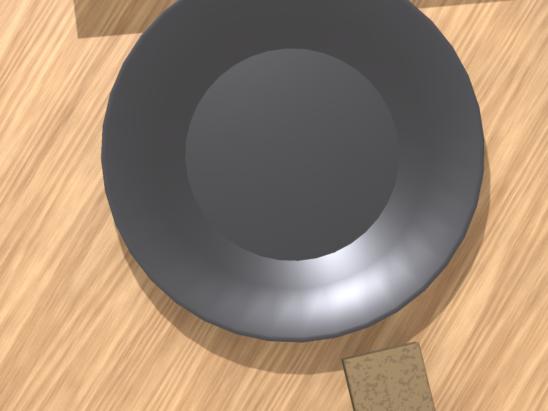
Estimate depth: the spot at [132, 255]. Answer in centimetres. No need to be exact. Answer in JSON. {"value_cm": 71}
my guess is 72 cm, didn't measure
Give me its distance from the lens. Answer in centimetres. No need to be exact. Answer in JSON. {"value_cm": 71}
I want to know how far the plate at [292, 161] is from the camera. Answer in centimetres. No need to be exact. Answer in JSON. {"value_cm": 74}
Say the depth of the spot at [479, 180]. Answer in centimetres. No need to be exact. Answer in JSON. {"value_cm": 71}
